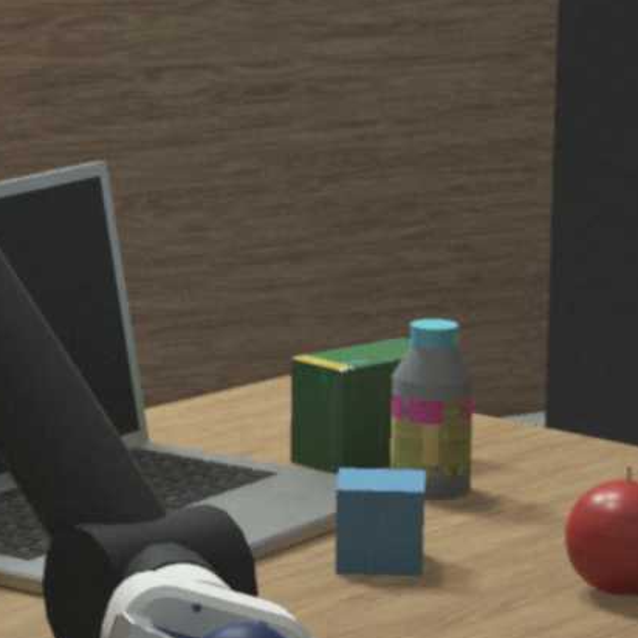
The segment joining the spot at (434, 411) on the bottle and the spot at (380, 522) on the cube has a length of 0.19 m.
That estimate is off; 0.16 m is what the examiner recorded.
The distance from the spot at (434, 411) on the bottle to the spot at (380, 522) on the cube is 0.16 m.
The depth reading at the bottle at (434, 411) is 2.05 m.
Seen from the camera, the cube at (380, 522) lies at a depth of 1.9 m.
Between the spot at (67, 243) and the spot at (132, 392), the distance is 0.1 m.
